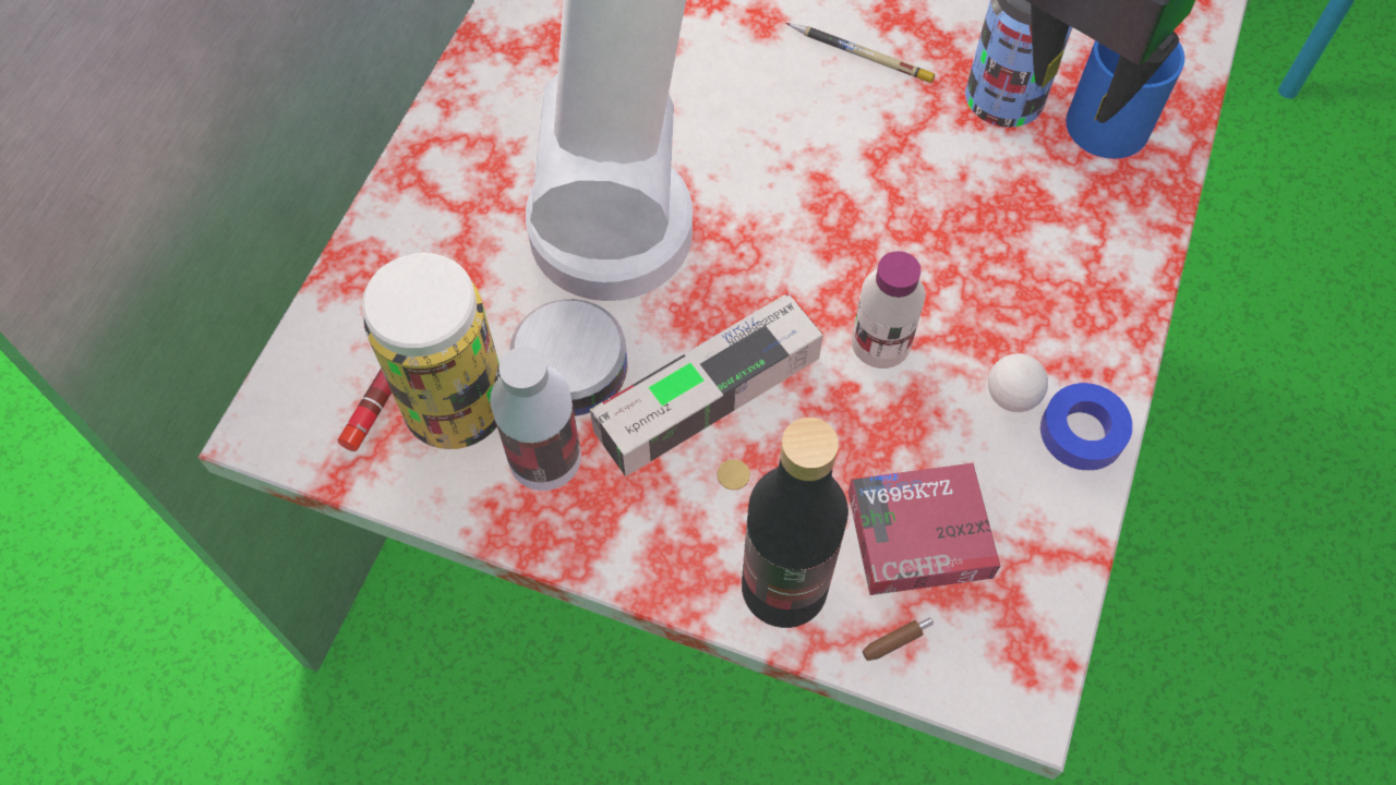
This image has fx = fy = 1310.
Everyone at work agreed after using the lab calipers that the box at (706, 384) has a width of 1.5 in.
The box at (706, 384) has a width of 1.5 in.
